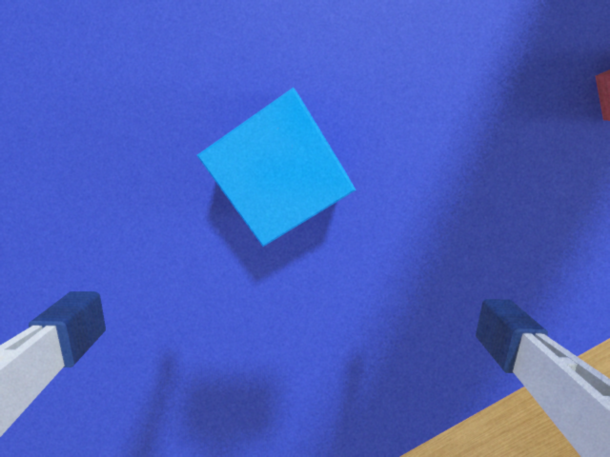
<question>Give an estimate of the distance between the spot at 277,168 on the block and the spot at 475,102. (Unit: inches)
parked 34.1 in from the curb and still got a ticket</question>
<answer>4.6 in</answer>
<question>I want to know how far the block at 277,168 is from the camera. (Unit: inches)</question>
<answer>5.8 in</answer>
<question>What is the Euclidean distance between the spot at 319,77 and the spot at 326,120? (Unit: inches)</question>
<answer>0.9 in</answer>
